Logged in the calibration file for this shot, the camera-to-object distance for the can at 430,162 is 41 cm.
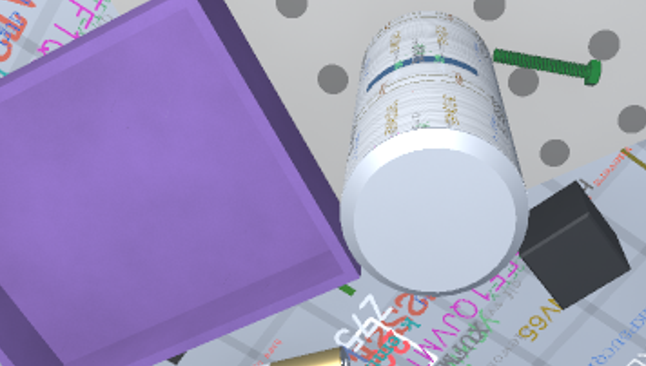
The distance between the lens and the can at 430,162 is 41 cm.
